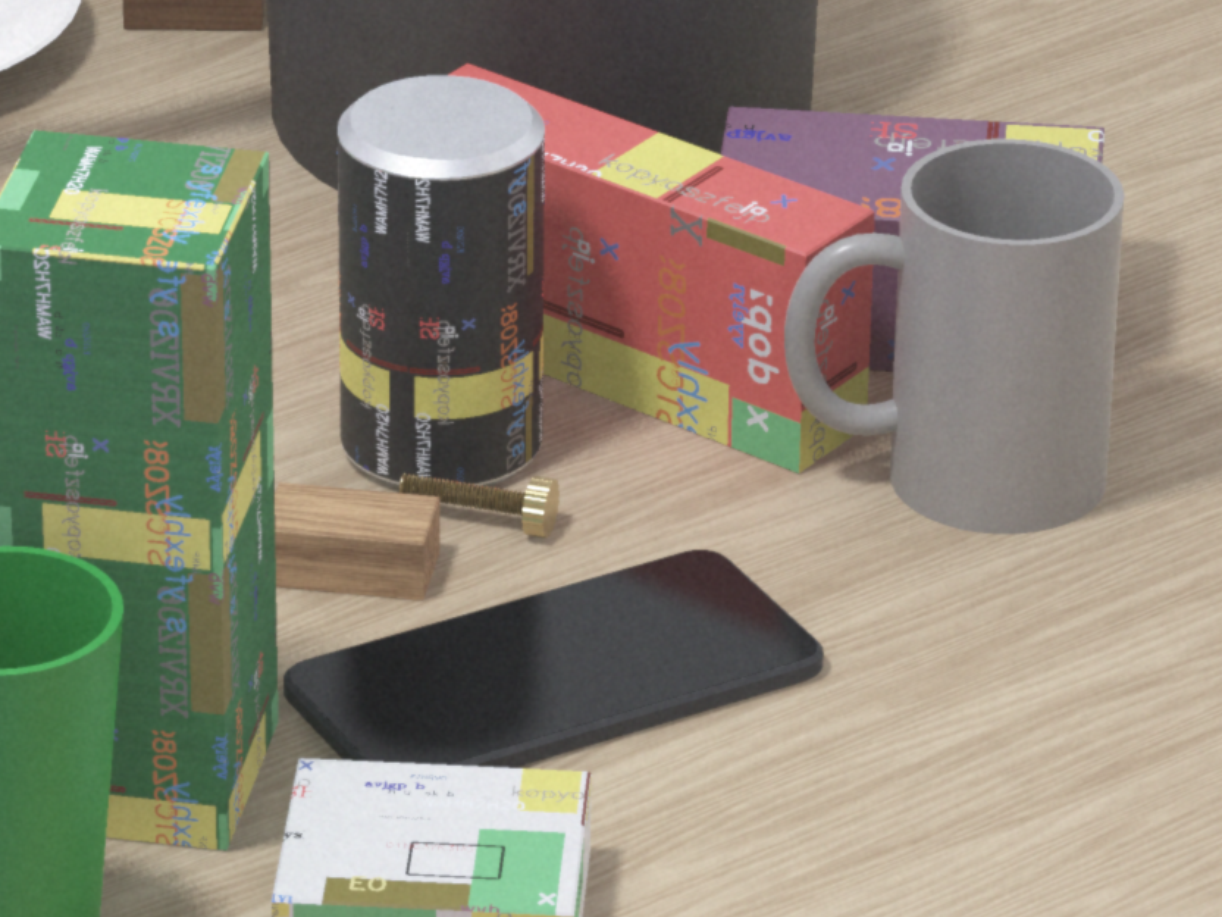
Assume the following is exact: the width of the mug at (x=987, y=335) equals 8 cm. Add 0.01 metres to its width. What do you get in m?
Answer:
0.09
